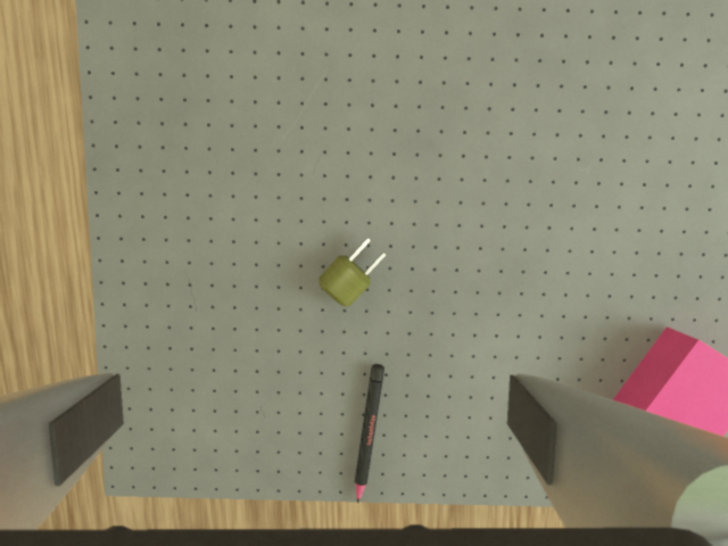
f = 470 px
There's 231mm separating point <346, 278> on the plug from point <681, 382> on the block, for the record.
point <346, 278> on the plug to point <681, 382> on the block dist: 231mm.
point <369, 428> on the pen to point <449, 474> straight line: 75mm.
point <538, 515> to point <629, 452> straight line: 336mm.
